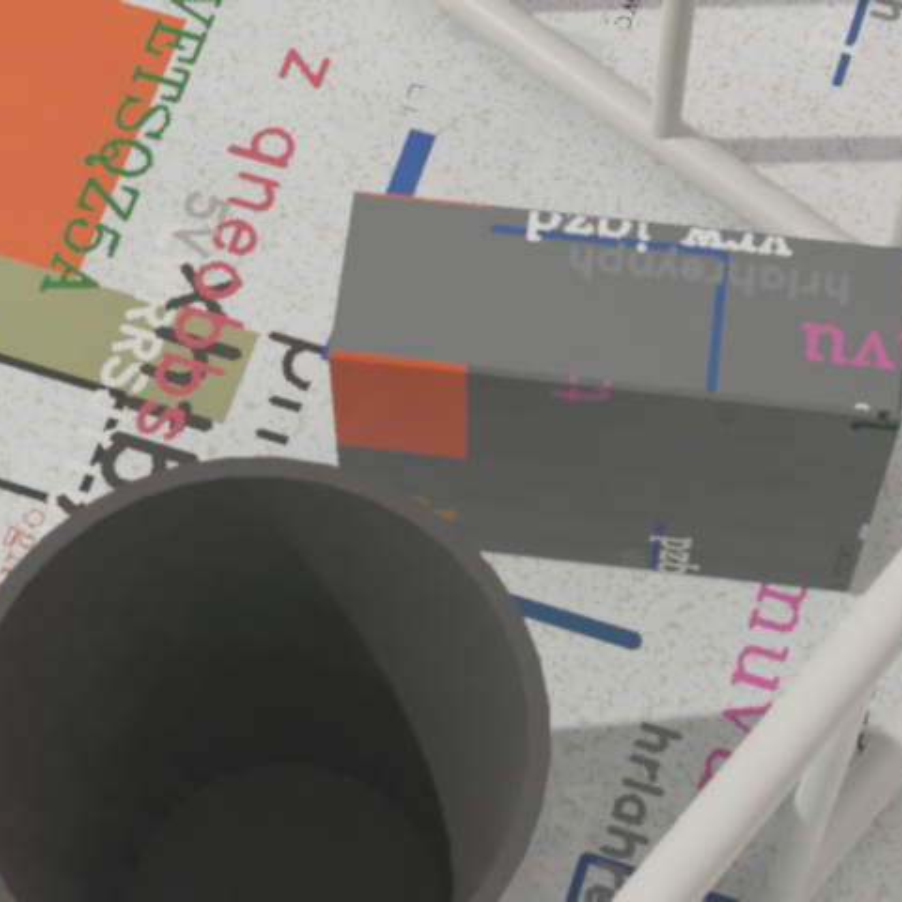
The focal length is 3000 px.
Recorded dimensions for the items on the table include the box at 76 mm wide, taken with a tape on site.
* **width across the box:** 76 mm
